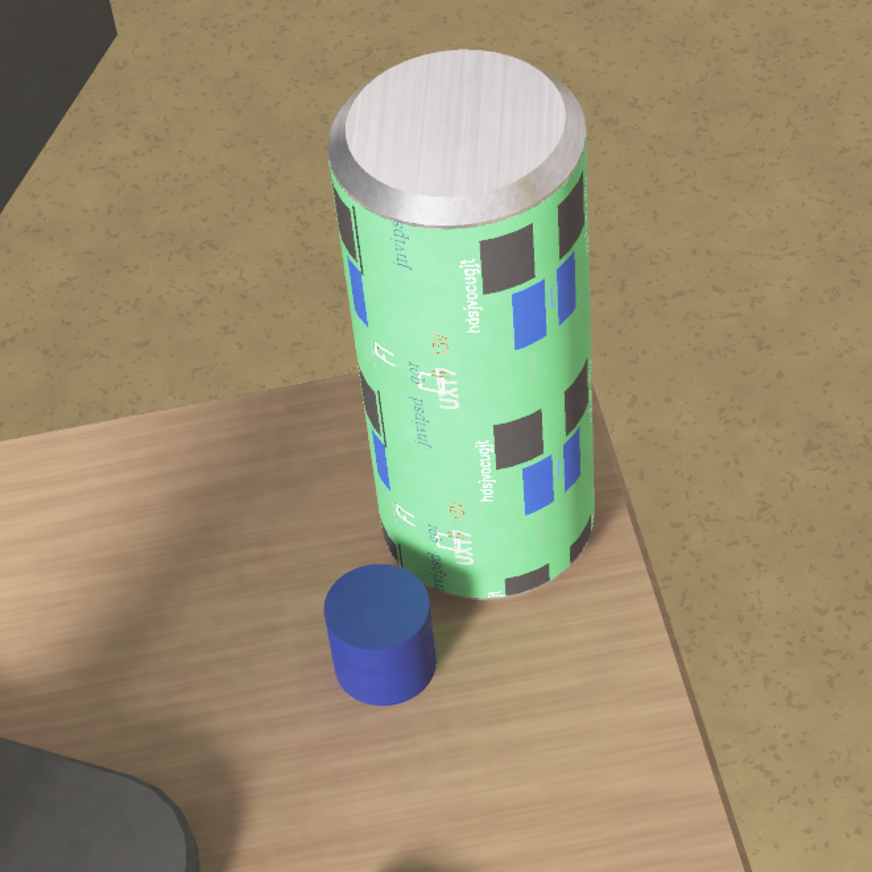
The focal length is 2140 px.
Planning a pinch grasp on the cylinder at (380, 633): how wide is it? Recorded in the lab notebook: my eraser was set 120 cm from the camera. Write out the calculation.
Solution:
Distance ≈ 49.5 cm
Endpoints: (330, 641), (432, 628)
Apparent size = √((432 − 330)² + (641 − 628)²) = 103 px
Real size = distance × apparent size / focal length = 49.5 × 103 / 2140 = 2.4 cm
